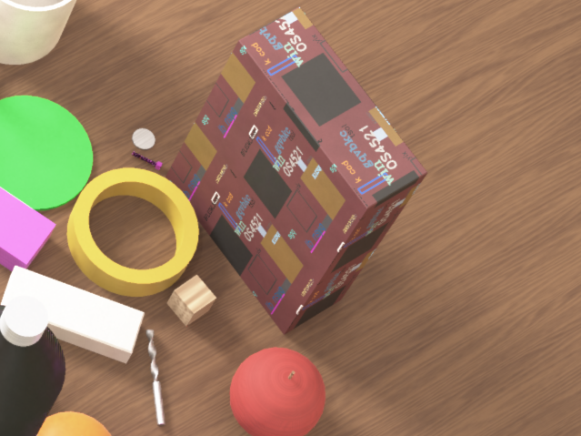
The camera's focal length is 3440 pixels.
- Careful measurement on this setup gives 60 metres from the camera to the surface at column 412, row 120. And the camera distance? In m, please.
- It looks closer to 2.8 metres, so I'd double-check that 60 metres.
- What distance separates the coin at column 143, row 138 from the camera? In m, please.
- 2.72 metres
